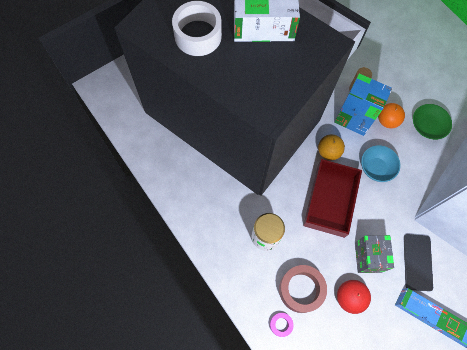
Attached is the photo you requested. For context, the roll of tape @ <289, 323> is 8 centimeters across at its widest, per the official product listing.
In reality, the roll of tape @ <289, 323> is 8 centimeters wide.
